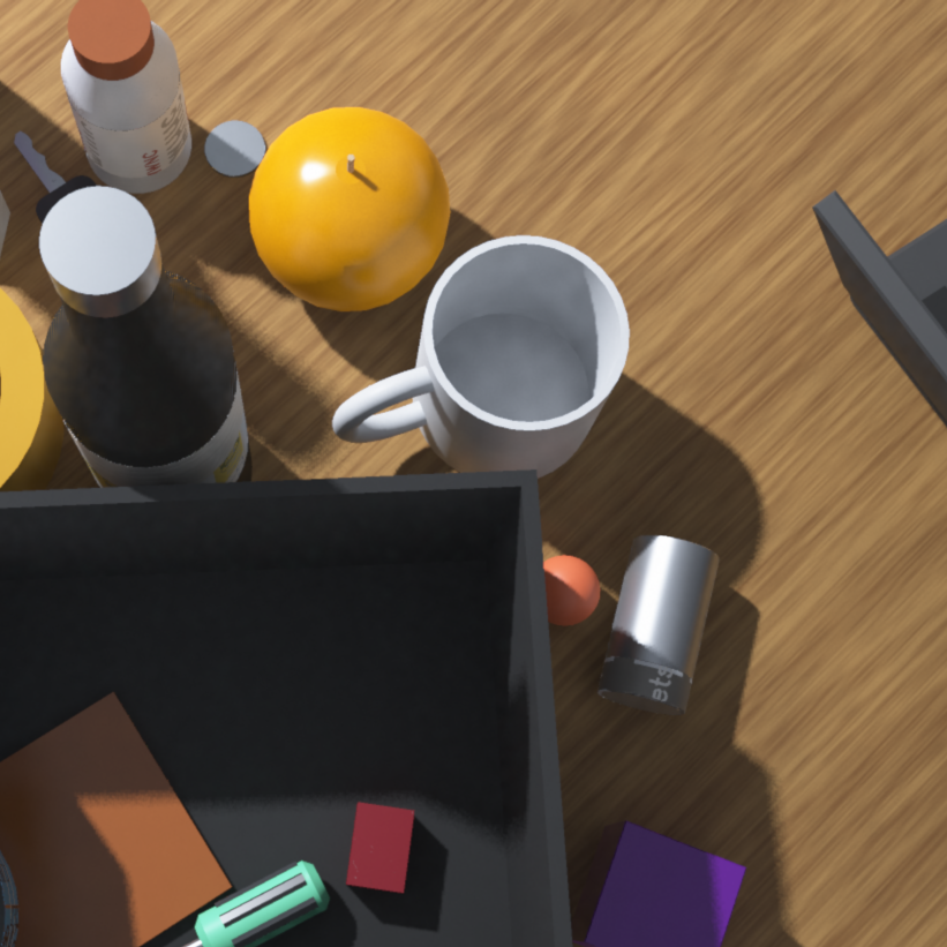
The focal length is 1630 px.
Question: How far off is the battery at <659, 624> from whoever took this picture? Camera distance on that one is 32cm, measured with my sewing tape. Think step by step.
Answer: Depth = 32.0 cm (given)
No estimate is needed, so the answer is 32.0 cm.
